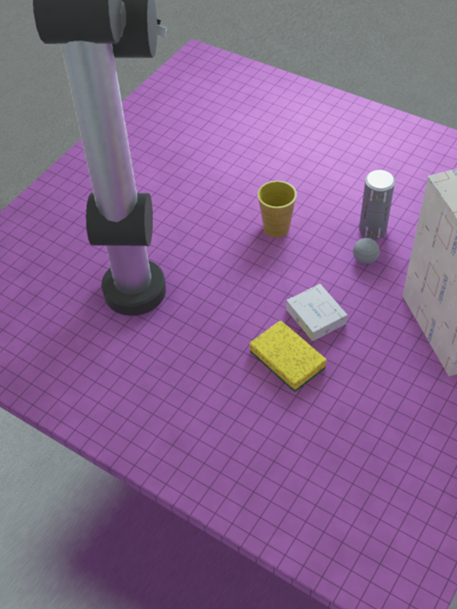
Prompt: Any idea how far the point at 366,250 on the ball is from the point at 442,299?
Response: 22.1 centimeters

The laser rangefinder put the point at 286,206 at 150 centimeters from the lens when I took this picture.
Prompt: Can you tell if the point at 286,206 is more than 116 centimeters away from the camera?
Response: yes

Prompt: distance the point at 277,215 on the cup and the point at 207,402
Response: 39.3 centimeters

